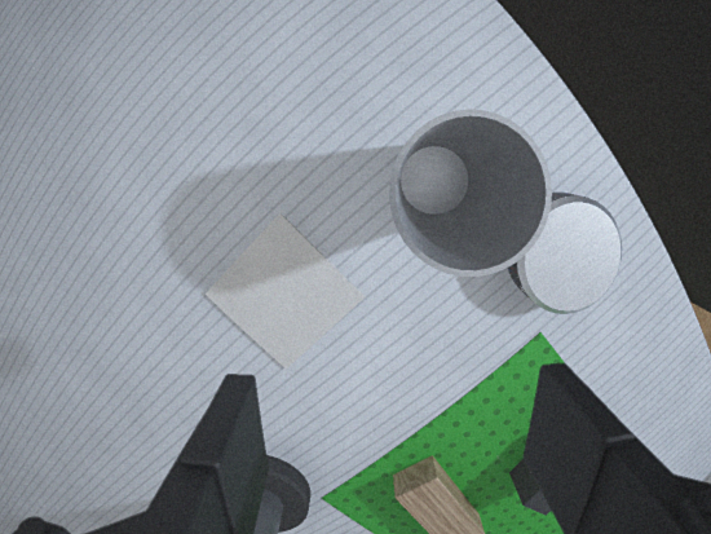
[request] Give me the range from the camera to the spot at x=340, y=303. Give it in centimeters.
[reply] 31.2
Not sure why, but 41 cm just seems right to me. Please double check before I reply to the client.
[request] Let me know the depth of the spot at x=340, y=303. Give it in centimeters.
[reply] 31.2
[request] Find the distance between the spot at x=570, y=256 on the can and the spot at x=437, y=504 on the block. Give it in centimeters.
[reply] 23.3
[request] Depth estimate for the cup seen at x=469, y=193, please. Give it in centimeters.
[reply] 28.2
